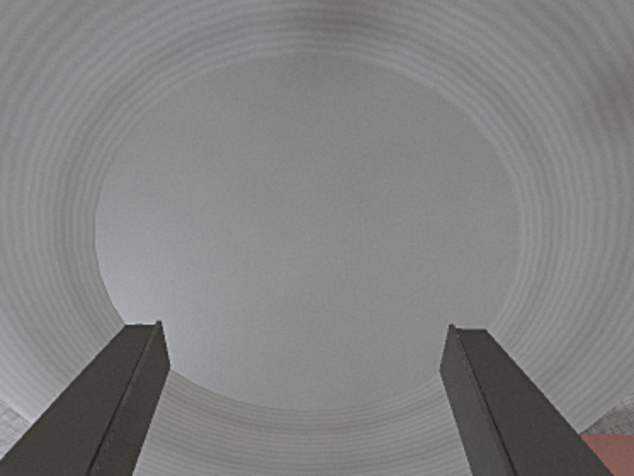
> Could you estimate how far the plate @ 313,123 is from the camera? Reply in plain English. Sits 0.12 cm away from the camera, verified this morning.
It looks closer to 0.117 m, so I'd double-check that 0.12 cm.
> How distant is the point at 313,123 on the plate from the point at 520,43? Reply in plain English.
It comes to 0.049 m.
